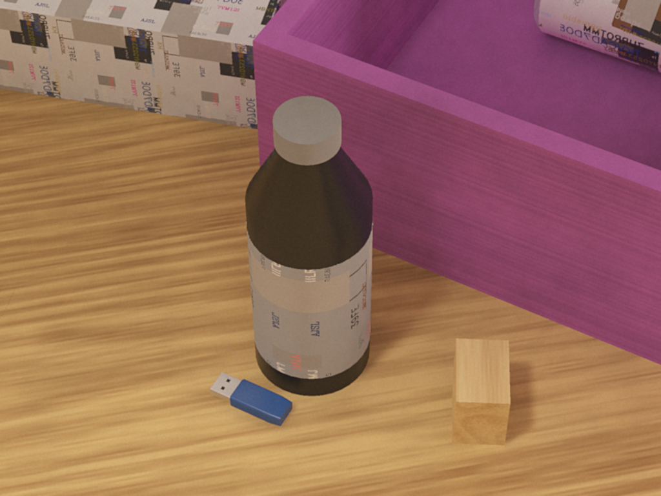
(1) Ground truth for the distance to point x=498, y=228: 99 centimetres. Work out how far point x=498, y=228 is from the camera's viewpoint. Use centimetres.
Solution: 99 centimetres
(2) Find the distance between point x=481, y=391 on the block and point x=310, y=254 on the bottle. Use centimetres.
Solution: About 13.7 centimetres
